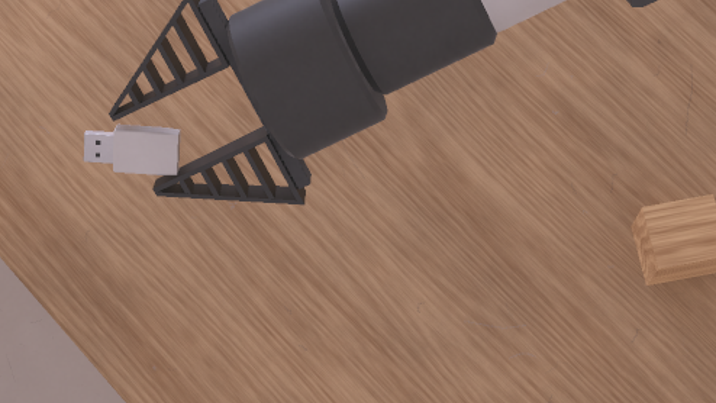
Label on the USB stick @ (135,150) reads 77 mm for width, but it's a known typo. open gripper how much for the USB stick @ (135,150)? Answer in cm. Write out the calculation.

Depth ≈ 54.7 cm
Edge pixels: (130, 171), (133, 125)
Size in the image = sqrt((133 - 130)^2 + (171 - 125)^2) = 46 px
Focal length ≈ 1370 px
Physical size = depth * size in the image / focal length = 54.7 * 46 / 1370 = 1.8 cm
